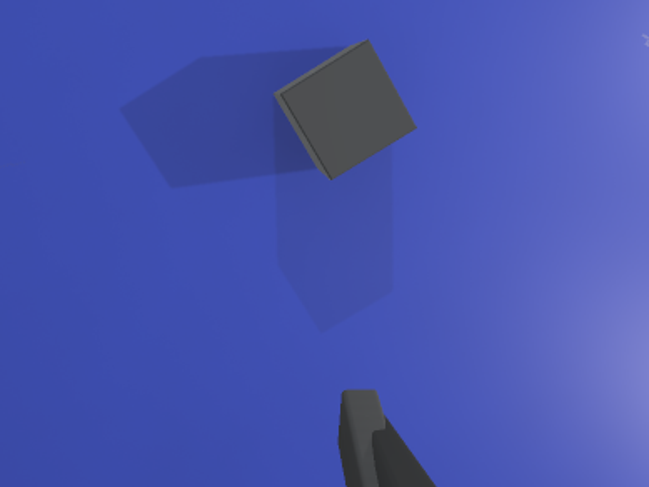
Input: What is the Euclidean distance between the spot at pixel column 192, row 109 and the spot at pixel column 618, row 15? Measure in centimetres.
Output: 12 centimetres
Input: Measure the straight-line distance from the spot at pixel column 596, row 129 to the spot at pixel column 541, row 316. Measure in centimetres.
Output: 6 centimetres
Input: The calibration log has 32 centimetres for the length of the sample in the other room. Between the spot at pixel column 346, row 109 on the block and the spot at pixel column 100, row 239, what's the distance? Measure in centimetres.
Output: 8 centimetres
